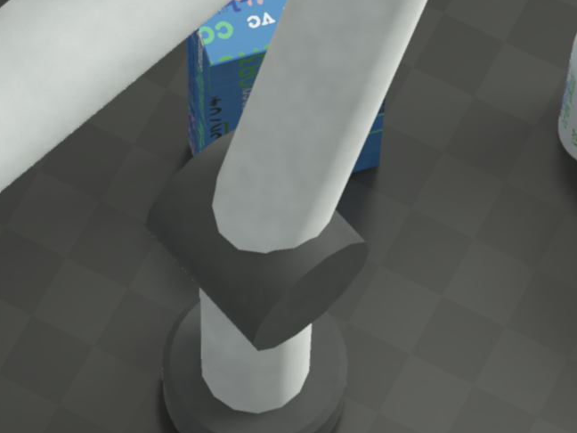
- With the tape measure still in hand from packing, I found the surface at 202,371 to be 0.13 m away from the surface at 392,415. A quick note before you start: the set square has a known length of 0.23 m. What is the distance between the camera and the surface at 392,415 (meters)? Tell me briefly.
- It's 2.39 m away.
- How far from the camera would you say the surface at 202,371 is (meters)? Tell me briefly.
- 2.34 m.
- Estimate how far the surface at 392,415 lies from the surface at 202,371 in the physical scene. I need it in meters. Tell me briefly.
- 0.13 m
